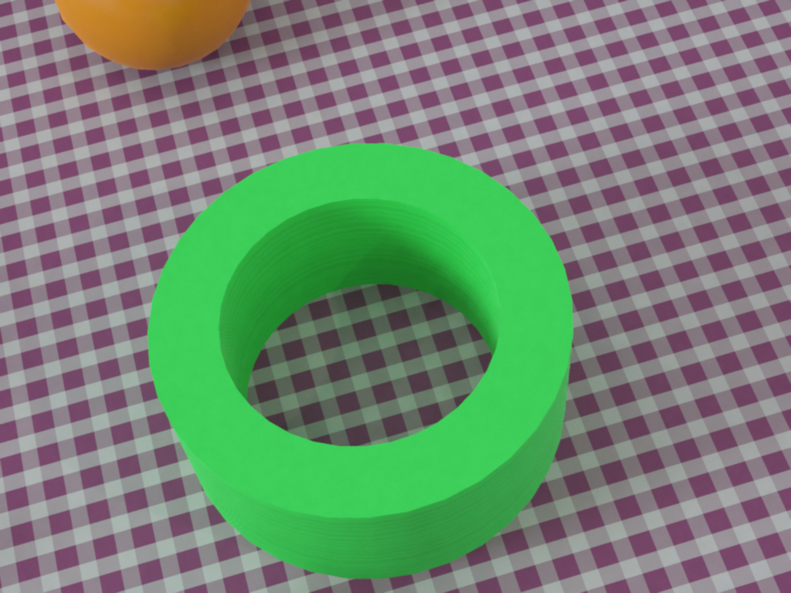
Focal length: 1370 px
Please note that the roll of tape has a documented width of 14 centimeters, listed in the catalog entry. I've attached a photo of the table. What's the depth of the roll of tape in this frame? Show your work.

Actual size = 14.0 cm (from the question)
Endpoints: (184, 451), (562, 262)
Size in pixels = sqrt((562 - 184)**2 + (451 - 262)**2) = 423 px
Distance = focal length * actual size / size in pixels = 1370 * 14.0 / 423 = 45.3 cm
